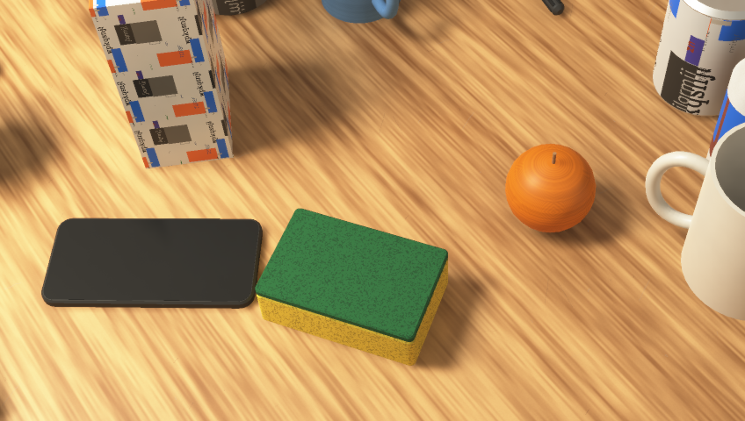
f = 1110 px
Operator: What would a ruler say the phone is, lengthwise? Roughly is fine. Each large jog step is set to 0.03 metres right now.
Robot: 0.15 metres.
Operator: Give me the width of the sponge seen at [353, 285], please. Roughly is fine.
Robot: 0.08 metres.
